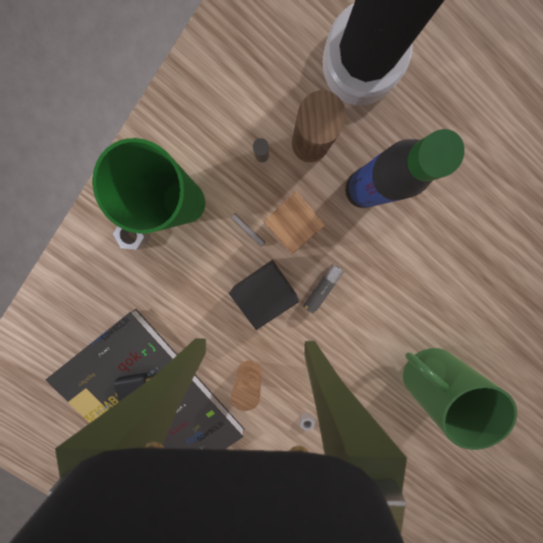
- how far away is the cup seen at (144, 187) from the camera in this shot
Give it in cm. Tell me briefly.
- Maybe 24.9 centimetres.
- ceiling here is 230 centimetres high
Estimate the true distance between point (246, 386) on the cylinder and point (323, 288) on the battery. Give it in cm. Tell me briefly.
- Looks like 14.7 centimetres.
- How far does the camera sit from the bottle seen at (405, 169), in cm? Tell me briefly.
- Looks like 17.4 centimetres.
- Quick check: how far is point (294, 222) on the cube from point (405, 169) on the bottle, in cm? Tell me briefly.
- approx 10.9 centimetres
